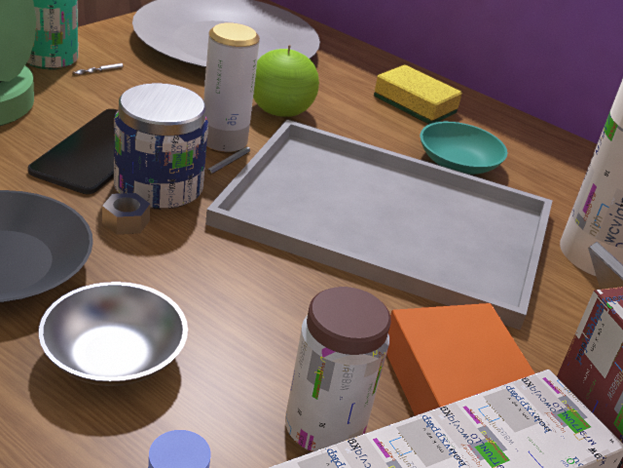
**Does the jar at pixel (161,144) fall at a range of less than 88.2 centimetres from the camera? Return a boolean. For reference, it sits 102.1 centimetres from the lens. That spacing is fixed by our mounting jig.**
False

